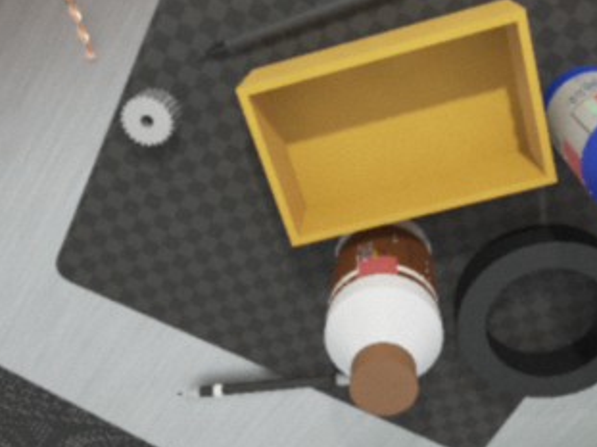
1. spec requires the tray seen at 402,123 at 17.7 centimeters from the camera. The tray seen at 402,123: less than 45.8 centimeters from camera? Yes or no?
yes
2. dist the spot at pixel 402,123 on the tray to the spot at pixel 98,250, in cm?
about 20.1 centimeters
